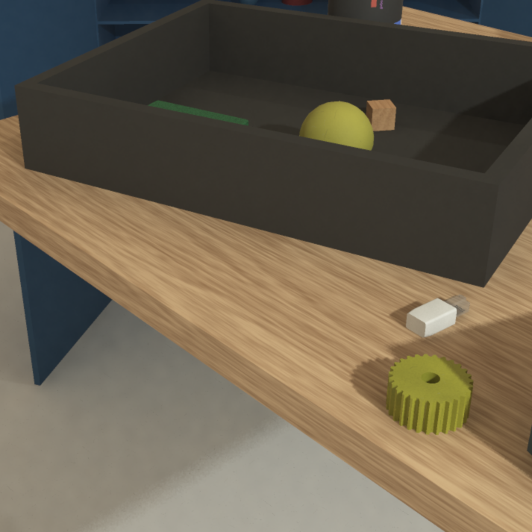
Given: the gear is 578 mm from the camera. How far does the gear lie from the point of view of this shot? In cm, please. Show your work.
Depth = 57.8 cm (as stated)
There's nothing to calculate: the depth is 57.8 cm.
